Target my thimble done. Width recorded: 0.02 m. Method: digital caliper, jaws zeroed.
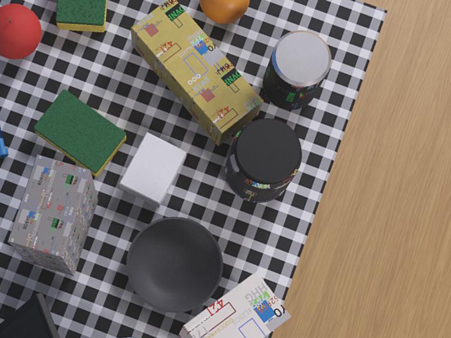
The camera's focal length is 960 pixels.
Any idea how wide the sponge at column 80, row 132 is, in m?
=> 0.07
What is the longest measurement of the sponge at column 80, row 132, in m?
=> 0.11
